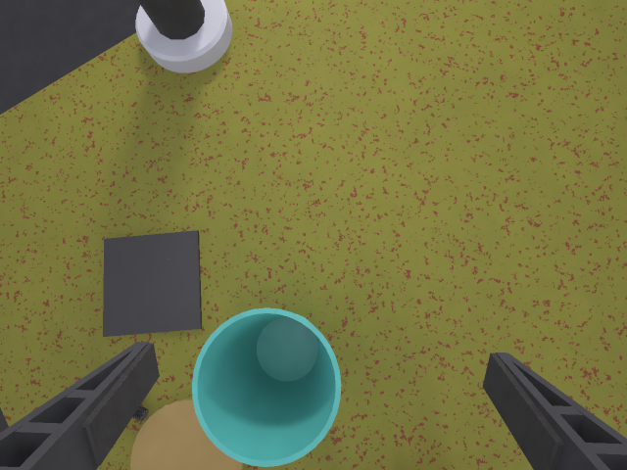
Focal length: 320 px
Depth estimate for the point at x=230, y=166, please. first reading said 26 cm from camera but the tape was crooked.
approximately 29.9 cm

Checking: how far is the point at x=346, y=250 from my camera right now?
approximately 28.3 cm

